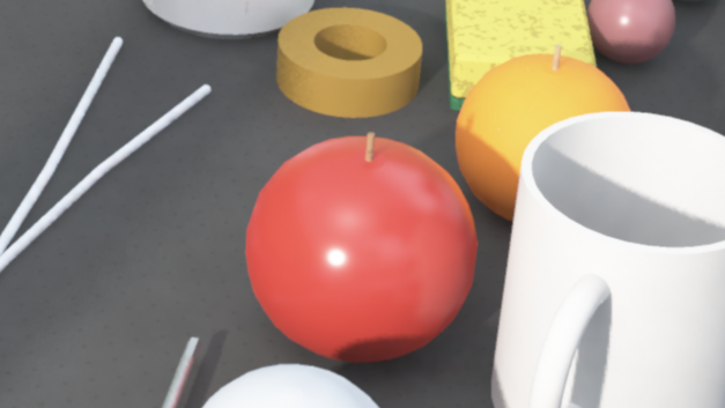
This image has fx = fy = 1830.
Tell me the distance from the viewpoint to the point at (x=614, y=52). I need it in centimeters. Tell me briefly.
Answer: 81.9cm from the camera.
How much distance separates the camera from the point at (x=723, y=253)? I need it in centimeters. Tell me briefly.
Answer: Estimated at 55.8cm.
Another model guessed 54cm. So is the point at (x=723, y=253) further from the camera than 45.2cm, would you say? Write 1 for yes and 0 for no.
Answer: 1
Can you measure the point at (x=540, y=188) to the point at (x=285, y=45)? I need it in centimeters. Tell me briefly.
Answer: It comes to 20.7cm.
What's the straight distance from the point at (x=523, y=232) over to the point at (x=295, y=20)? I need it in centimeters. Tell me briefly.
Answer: Straight line: 25.4cm.
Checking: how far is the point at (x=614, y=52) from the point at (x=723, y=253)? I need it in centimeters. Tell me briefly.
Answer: ~27.3cm
